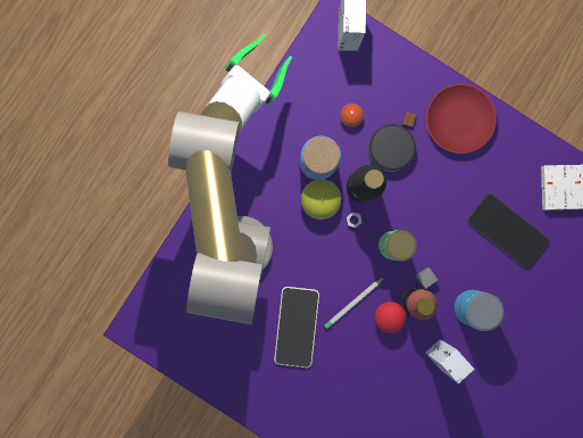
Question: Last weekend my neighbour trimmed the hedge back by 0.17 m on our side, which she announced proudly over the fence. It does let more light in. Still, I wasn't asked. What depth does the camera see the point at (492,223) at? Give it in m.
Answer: 1.9 m

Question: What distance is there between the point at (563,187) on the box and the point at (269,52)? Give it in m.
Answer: 1 m

